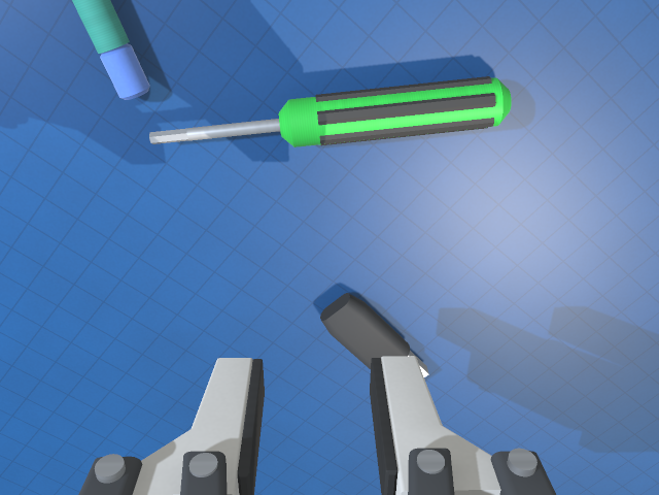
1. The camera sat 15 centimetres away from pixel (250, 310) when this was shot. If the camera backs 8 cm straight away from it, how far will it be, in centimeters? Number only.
23
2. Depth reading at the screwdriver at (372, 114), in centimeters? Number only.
11.6
